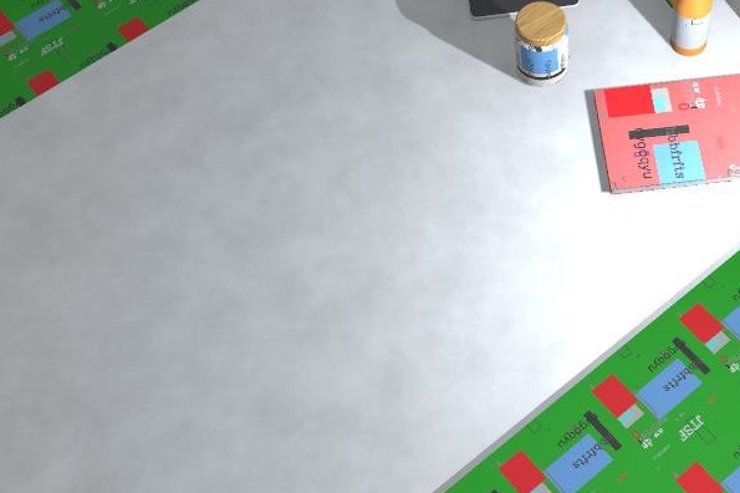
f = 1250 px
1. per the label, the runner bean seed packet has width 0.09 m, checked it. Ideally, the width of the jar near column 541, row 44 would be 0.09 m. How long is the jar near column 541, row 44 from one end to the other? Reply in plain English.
Roughly 0.11 m.
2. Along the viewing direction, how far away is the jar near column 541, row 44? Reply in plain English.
It's roughly 1.54 m from the lens.
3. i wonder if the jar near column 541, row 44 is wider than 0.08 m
nope
